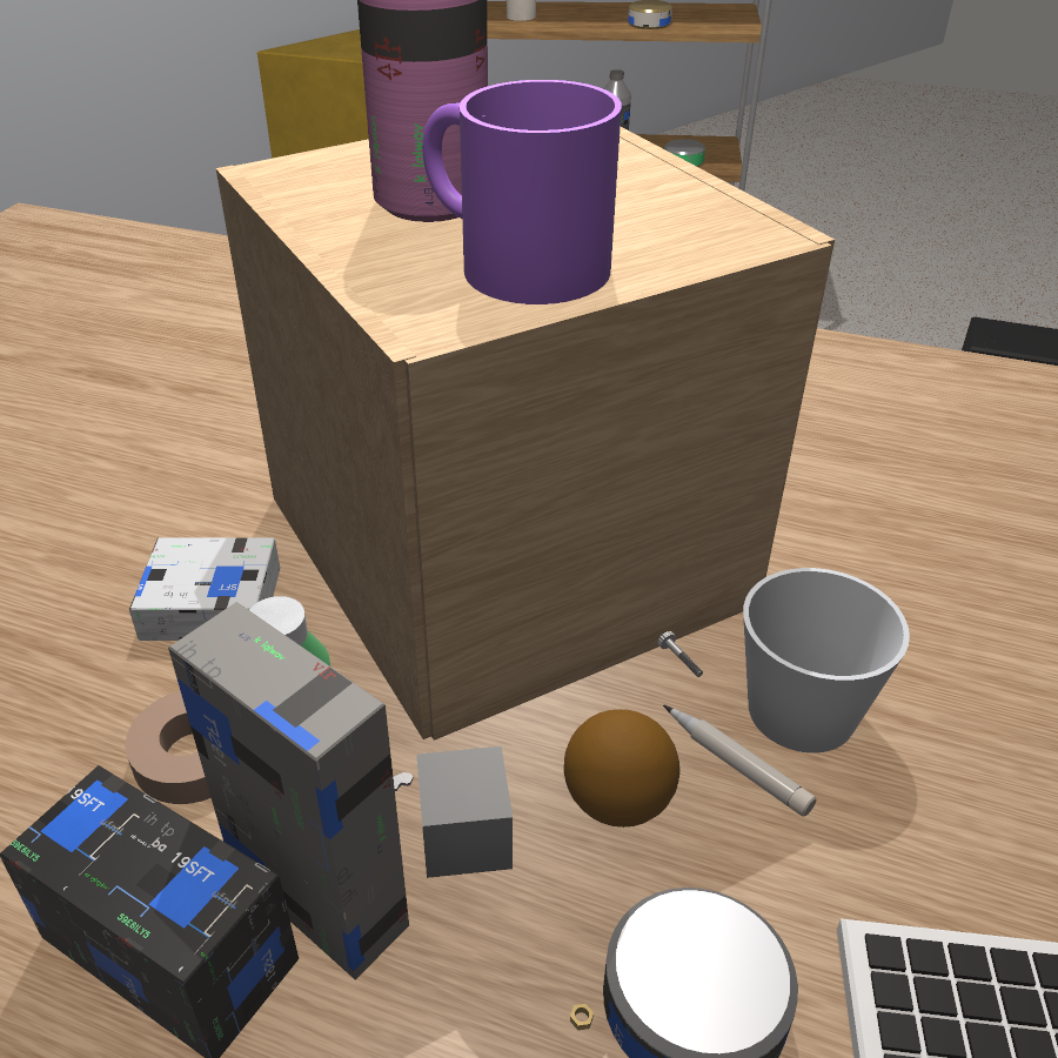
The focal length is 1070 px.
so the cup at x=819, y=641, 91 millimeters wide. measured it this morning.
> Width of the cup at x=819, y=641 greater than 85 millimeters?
Yes.
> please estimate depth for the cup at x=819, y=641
704 millimeters.
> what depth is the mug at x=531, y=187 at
516 millimeters.
